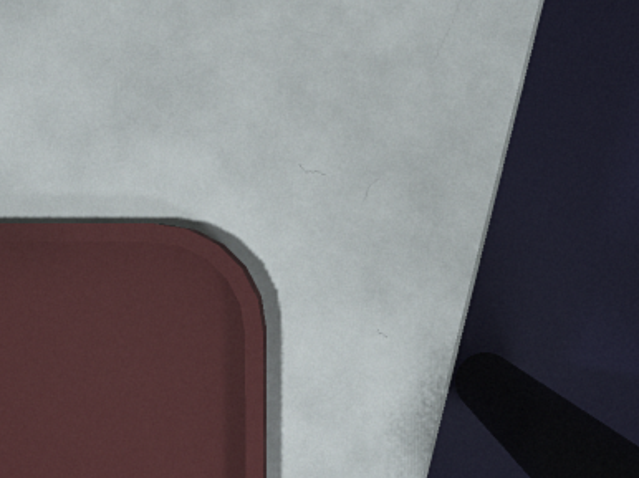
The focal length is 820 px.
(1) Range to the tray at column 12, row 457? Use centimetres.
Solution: 30.7 centimetres
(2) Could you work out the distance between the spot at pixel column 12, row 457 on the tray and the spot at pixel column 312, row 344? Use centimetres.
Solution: 12.3 centimetres
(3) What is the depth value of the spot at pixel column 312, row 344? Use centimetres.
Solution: 31.1 centimetres
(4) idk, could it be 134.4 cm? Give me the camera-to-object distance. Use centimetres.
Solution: 31.1 centimetres
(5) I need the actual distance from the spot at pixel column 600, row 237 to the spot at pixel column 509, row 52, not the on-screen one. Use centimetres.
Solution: 99 centimetres
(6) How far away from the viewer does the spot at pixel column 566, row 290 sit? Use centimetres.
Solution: 123.6 centimetres
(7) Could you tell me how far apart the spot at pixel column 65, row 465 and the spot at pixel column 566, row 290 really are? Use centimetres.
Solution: 103.9 centimetres
